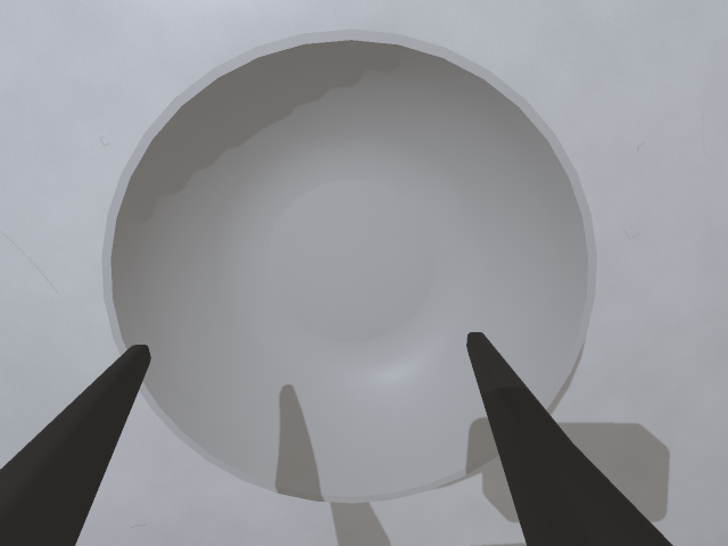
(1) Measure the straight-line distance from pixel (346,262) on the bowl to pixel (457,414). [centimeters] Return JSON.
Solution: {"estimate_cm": 7.8}
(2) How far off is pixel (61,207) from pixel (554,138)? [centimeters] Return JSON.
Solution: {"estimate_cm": 19.3}
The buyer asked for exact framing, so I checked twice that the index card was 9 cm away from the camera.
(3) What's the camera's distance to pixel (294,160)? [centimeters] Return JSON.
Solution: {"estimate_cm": 20.2}
